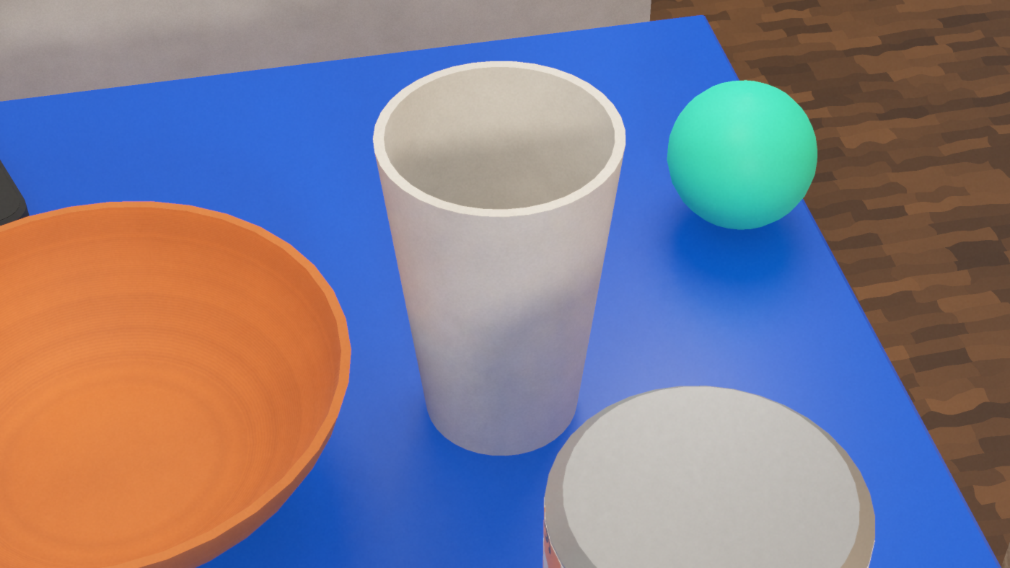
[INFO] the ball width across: 53mm
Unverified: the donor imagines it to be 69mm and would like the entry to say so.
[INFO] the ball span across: 53mm
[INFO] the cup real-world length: 123mm
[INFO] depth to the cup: 438mm
